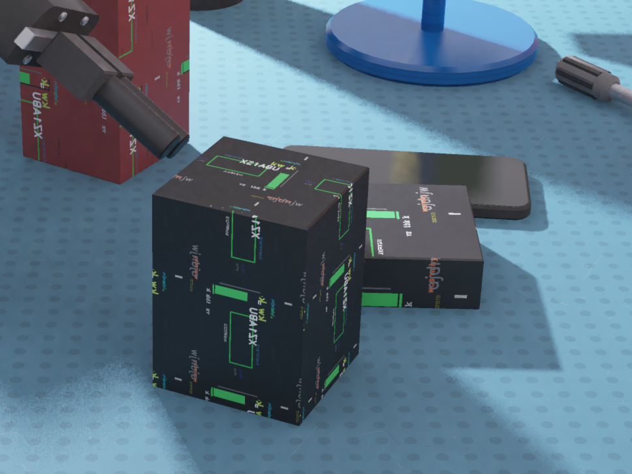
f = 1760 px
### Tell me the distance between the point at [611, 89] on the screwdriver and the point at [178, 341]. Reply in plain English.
Between the point at [611, 89] on the screwdriver and the point at [178, 341], the distance is 435mm.

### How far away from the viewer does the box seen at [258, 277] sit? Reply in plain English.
The depth of the box seen at [258, 277] is 751mm.

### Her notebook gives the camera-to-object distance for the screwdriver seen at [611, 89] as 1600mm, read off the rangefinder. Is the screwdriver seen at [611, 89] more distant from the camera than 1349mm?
yes

